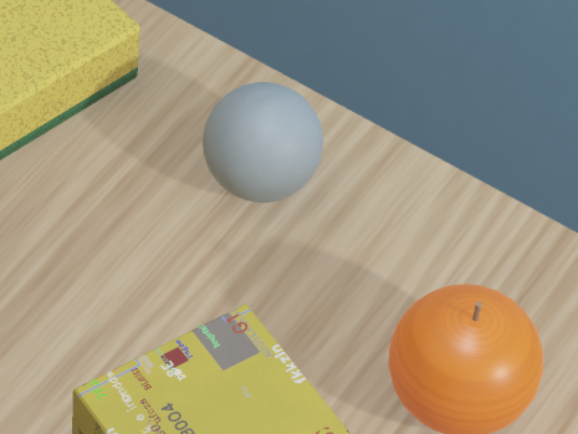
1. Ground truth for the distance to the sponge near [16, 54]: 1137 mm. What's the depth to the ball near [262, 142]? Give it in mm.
approximately 1100 mm
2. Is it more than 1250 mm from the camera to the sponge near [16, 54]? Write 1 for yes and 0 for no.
0
